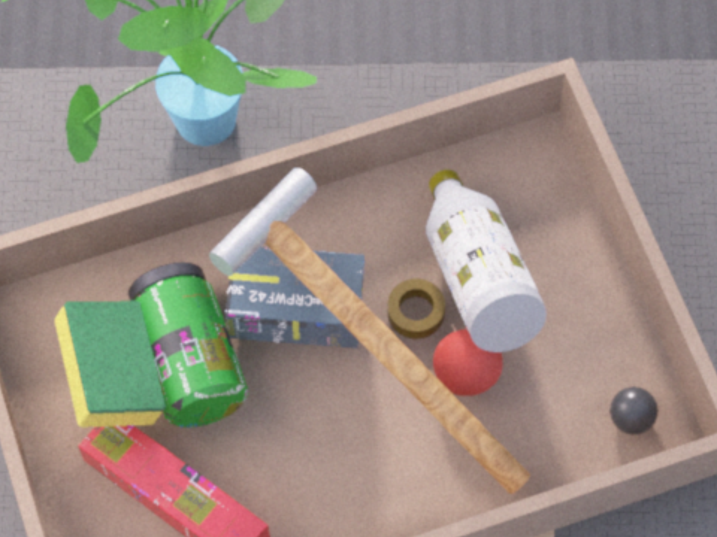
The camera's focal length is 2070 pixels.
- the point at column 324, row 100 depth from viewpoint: 6.5 ft.
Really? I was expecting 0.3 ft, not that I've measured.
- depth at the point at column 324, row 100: 6.5 ft.
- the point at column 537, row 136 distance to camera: 6.4 ft.
